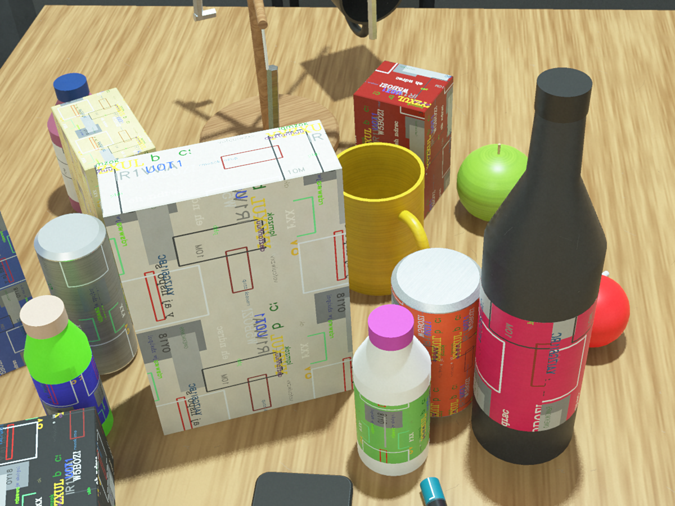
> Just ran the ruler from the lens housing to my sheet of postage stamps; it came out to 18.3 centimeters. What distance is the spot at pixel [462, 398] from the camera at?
72.4 centimeters
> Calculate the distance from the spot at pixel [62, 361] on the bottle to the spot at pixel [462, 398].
29.3 centimeters
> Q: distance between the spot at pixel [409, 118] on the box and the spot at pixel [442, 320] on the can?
24.3 centimeters
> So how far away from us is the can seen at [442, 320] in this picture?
65.9 centimeters
